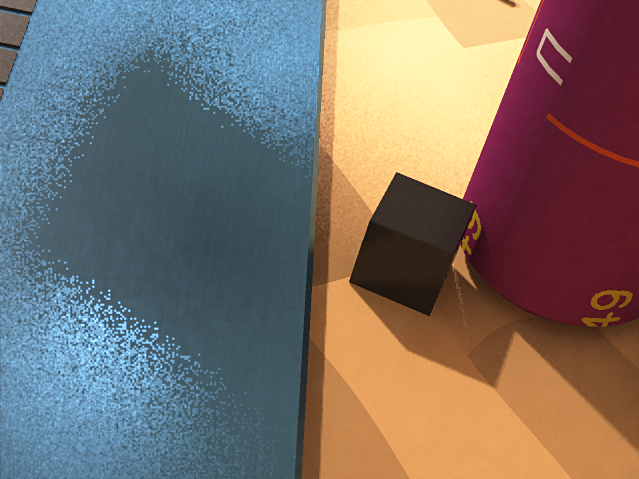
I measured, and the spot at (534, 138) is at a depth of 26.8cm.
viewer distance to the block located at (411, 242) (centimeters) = 27.6
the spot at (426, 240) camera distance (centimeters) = 27.5
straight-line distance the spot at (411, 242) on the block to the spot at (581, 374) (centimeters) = 4.8
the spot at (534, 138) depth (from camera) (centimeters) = 26.8
